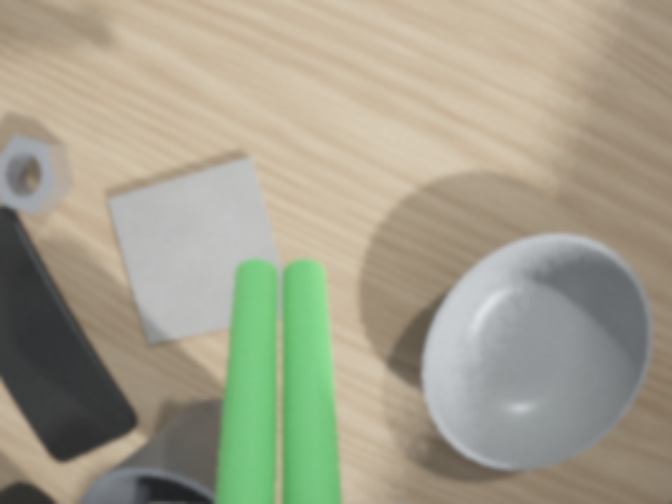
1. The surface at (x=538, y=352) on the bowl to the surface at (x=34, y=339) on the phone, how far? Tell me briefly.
Just about 27.7 cm.
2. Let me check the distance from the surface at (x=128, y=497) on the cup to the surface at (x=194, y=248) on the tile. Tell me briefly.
The distance is about 12.9 cm.
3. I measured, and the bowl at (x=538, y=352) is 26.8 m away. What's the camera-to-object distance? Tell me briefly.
Roughly 26.8 cm. The 26.8 m figure must have the wrong number or unit.
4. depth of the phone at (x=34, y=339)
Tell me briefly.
It's roughly 27.6 cm from the lens.
